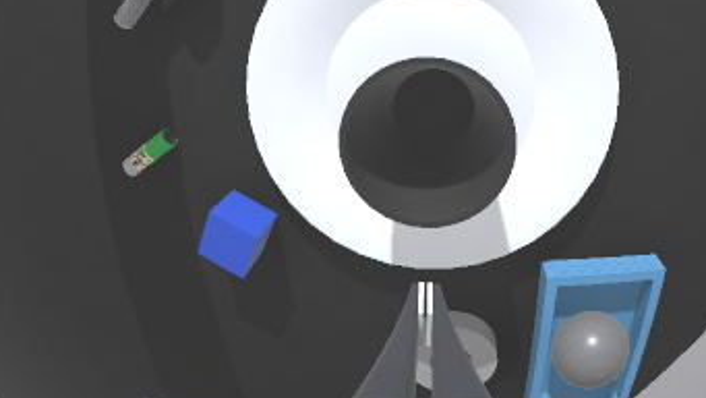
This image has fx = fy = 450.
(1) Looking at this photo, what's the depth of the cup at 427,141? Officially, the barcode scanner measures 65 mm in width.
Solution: about 263 mm
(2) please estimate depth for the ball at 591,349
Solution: about 252 mm
